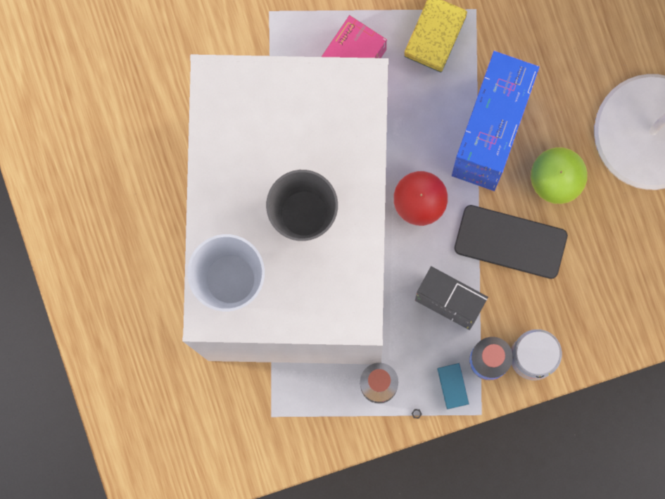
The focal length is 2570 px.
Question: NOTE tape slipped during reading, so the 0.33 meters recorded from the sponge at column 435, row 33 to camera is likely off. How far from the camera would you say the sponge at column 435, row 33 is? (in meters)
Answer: 3.54 metres.

